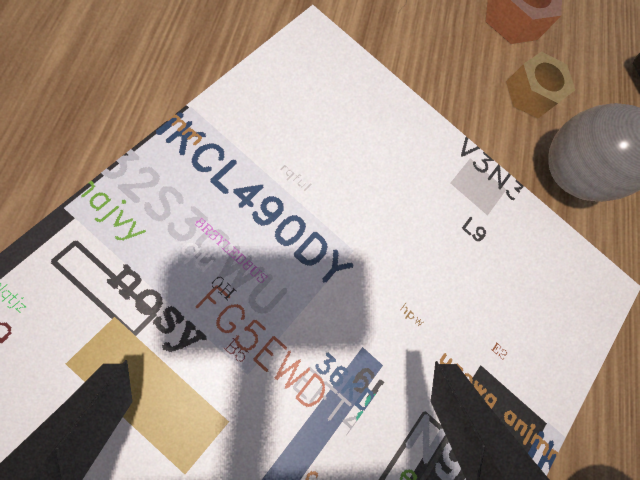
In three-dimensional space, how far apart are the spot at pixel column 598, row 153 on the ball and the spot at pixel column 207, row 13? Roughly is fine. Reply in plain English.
Going straight from the spot at pixel column 598, row 153 on the ball to the spot at pixel column 207, row 13 covers 18 centimeters.
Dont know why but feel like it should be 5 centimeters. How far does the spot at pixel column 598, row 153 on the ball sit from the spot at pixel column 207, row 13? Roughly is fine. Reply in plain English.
Taking depth into account, the spot at pixel column 598, row 153 on the ball and the spot at pixel column 207, row 13 are 18 centimeters apart.
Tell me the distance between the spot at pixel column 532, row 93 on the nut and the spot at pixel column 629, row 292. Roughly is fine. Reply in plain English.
Measured in 3D, the distance from the spot at pixel column 532, row 93 on the nut to the spot at pixel column 629, row 292 is 11 centimeters.
